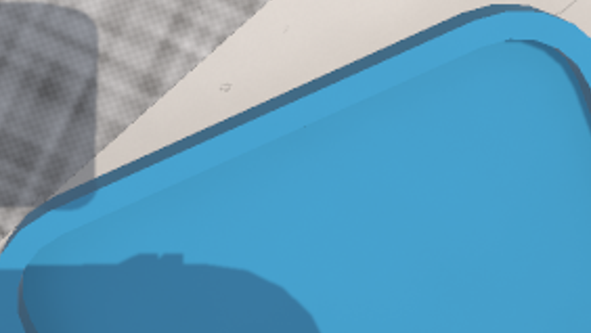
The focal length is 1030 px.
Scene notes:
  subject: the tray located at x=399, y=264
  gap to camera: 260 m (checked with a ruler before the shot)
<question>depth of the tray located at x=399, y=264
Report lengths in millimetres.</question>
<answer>About 263 mm, going by the photo. Is 260 m a typo?</answer>
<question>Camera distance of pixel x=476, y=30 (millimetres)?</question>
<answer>Its depth is about 238 mm.</answer>
